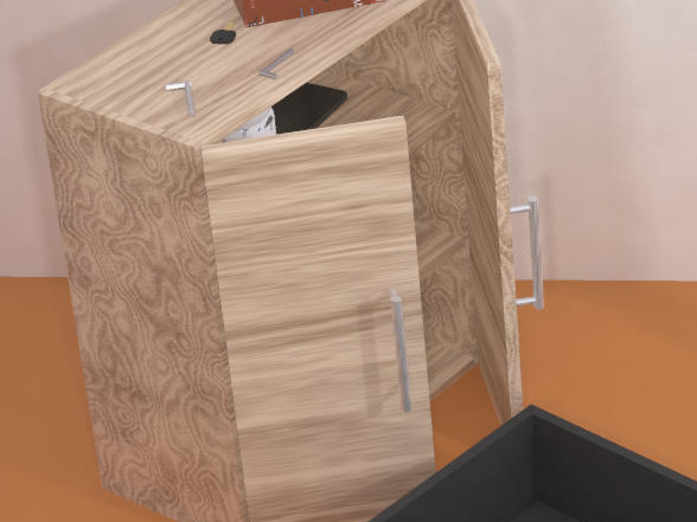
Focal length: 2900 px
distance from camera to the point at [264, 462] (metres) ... 3.05
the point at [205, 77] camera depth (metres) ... 2.97
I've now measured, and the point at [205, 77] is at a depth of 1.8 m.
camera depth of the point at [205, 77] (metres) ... 1.8
